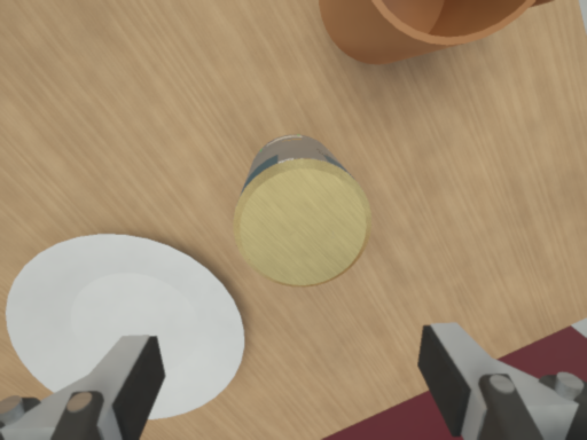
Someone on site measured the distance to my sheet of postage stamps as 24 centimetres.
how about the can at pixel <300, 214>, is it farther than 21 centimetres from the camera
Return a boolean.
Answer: false
